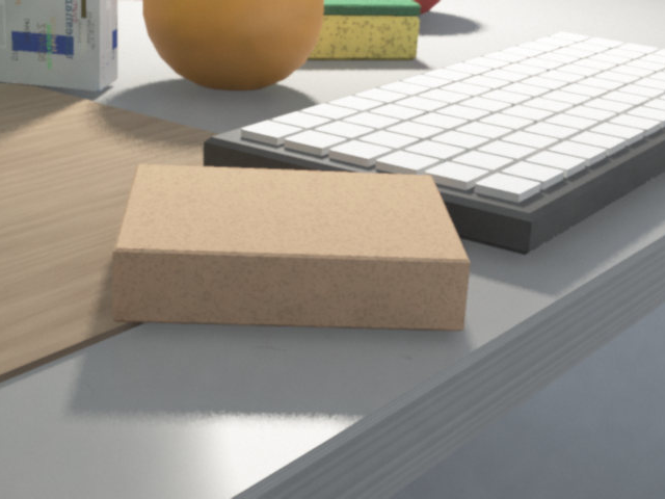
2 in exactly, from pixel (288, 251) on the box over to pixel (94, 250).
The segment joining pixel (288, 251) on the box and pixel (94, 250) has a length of 2 in.
